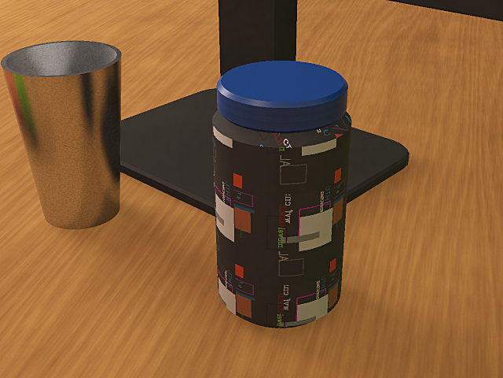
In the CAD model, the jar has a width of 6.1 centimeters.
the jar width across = 6.1 centimeters
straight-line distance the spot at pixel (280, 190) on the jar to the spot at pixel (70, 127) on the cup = 14.7 centimeters
